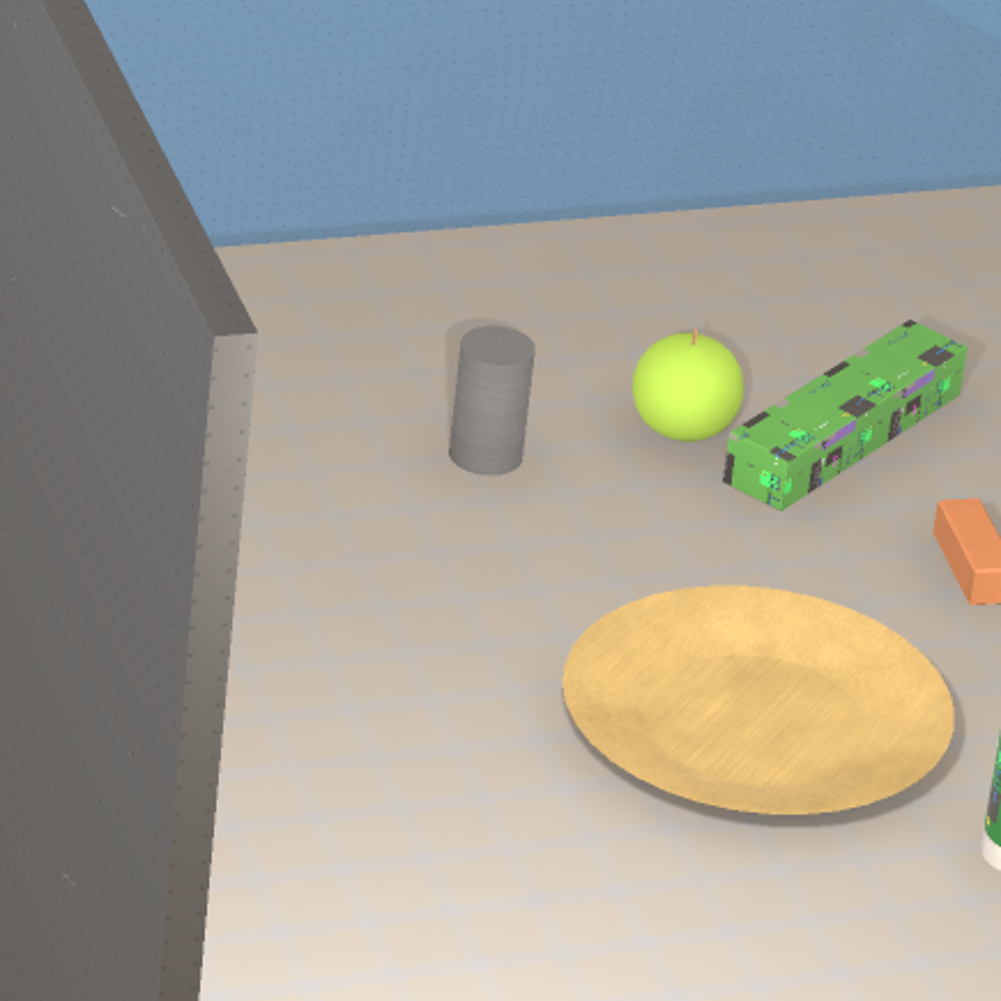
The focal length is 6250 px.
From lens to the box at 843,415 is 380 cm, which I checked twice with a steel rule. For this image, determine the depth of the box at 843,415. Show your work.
Distance from the camera = 380.0 cm (from the question)
So the depth is 380.0 cm.
